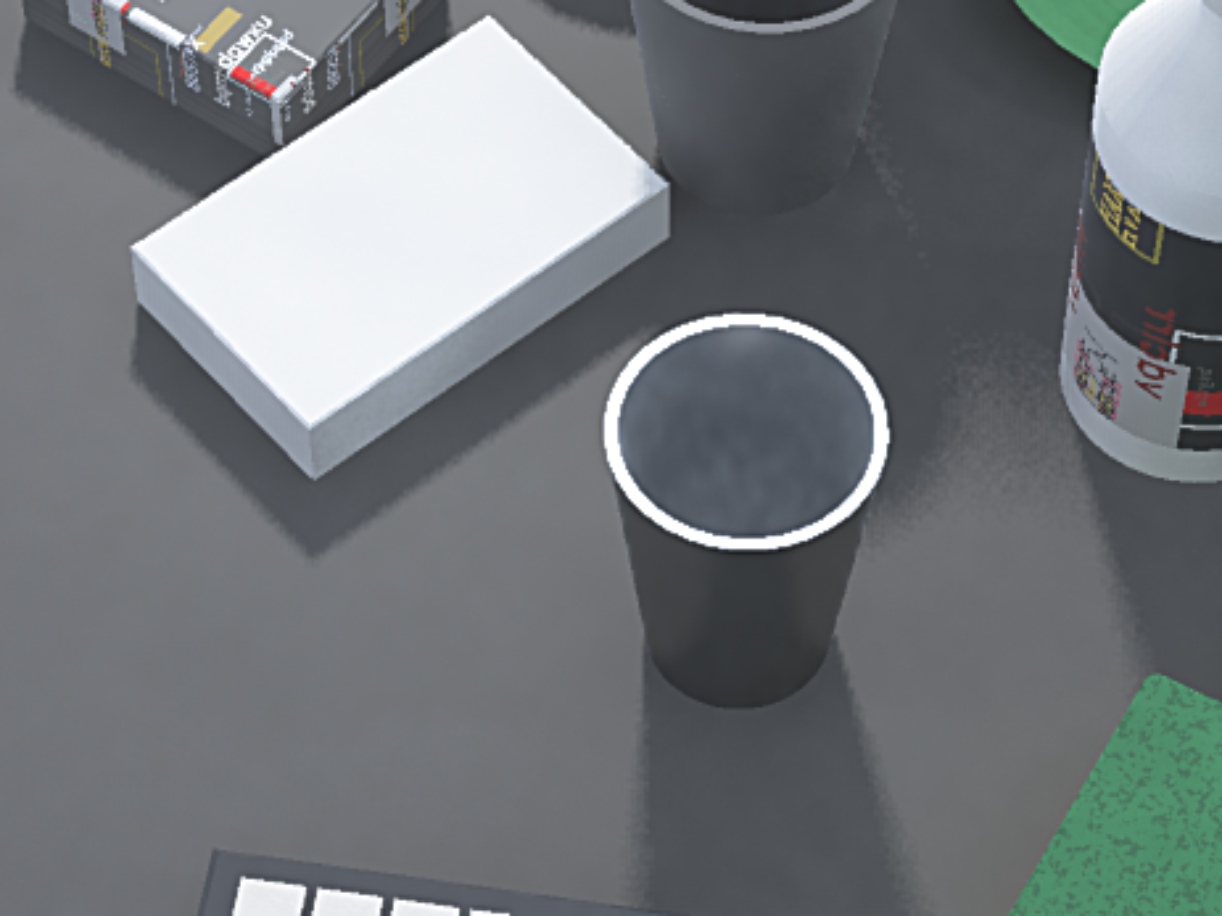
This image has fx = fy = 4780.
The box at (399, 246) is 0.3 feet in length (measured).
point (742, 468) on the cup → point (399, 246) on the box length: 0.3 feet
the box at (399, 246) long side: 0.3 feet
